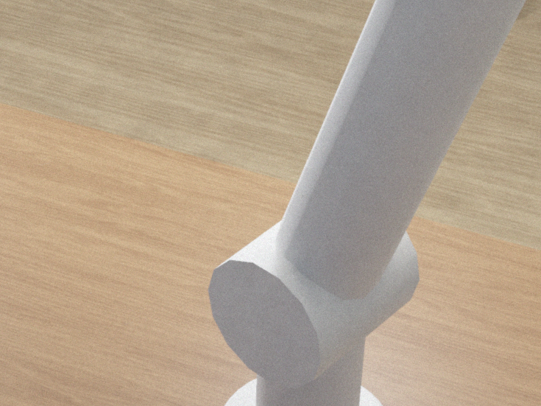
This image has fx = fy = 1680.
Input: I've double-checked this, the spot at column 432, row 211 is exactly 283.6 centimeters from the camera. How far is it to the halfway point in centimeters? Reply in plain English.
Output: That comes to 141.8 centimeters.
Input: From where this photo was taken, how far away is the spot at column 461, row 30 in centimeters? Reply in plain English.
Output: The camera is 89.1 centimeters from the spot at column 461, row 30.
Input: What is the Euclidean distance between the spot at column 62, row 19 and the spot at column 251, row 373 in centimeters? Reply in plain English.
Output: I get 204.7 centimeters.
